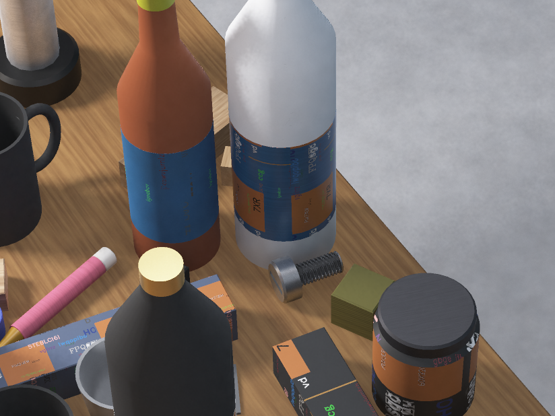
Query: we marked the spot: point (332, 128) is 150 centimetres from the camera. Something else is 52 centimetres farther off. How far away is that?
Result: 202 centimetres
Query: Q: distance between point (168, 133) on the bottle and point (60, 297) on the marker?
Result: 17 centimetres
